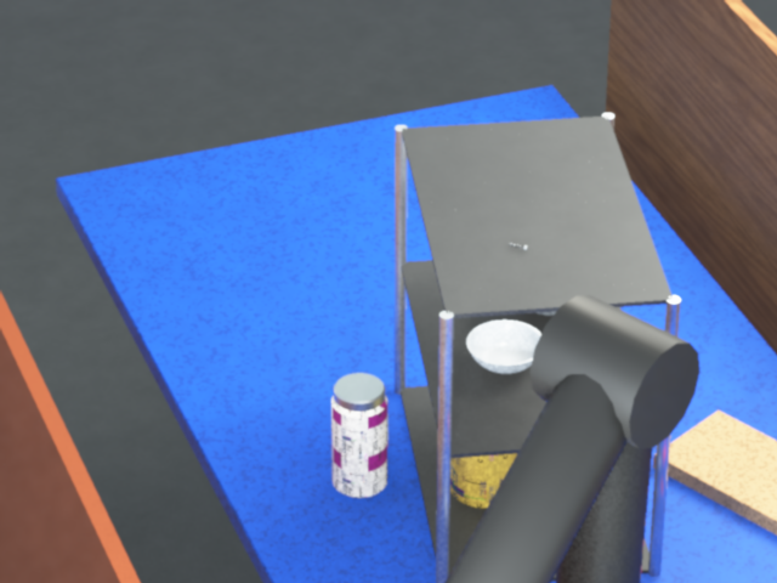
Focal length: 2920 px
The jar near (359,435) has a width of 0.06 m.
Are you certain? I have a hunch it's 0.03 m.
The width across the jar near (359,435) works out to 0.06 m.
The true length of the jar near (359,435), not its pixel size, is 0.15 m.
